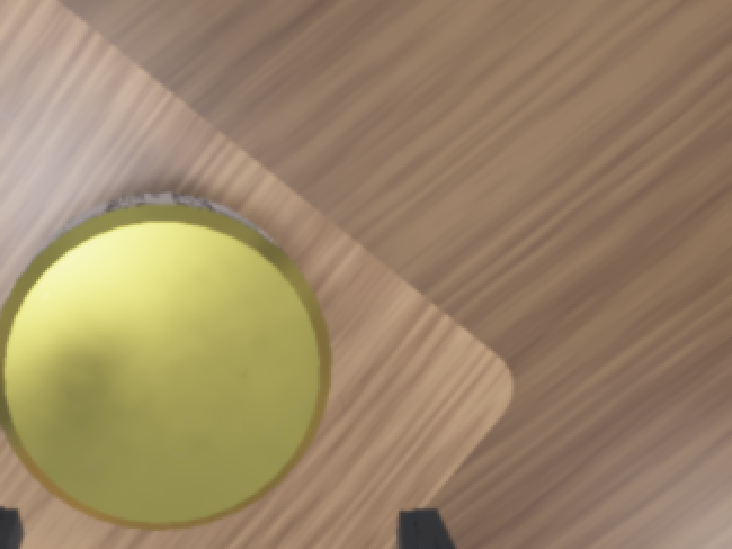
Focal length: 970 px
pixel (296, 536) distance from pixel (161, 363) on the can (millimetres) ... 84
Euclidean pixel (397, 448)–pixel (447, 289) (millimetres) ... 50
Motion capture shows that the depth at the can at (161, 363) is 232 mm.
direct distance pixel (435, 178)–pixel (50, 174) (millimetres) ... 105
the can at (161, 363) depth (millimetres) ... 232
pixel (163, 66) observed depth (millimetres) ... 254
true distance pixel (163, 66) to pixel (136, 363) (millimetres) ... 79
